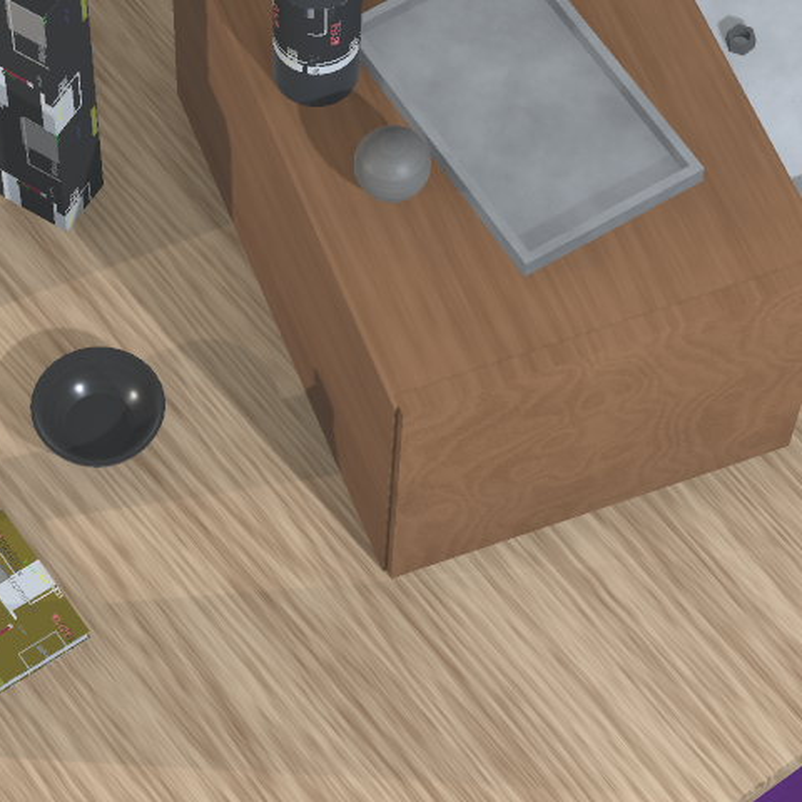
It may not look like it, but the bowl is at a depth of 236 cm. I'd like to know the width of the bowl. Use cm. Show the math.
Depth = 236.0 cm, as given
Edges: (30, 406), (164, 406)
Span in the image = 164 - 30 = 134 px
Focal length ~ 3180 px
Actual span = depth * span in the image / focal length = 236.0 * 134 / 3180 = 9.9 cm
